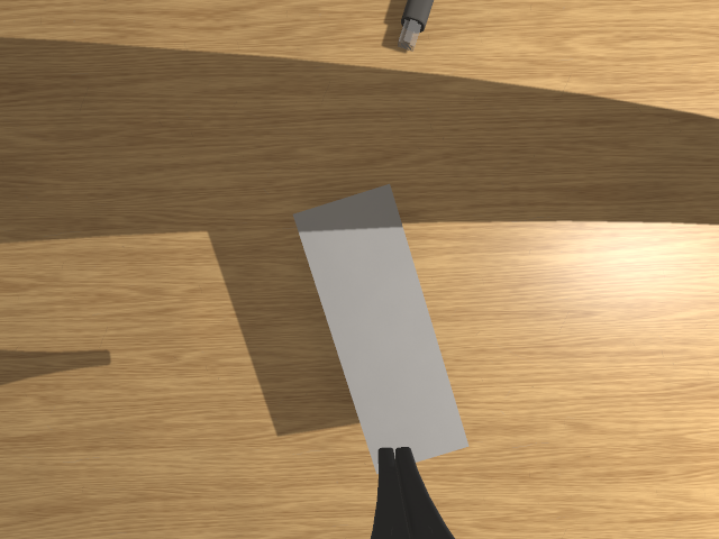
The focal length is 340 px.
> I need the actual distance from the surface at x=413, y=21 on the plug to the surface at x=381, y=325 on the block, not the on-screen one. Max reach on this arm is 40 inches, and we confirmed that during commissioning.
The direct distance between the surface at x=413, y=21 on the plug and the surface at x=381, y=325 on the block works out to 8 inches.
